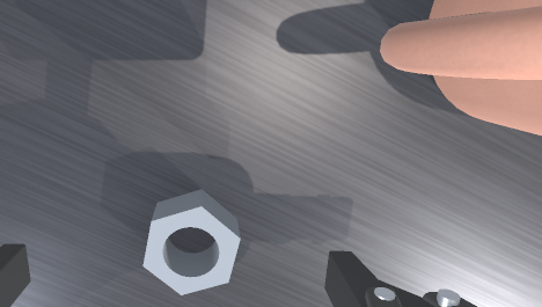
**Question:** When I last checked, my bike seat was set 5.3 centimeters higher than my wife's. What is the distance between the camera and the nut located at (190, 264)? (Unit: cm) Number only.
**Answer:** 14

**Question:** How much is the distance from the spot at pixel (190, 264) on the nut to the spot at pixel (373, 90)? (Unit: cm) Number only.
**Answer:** 9.3

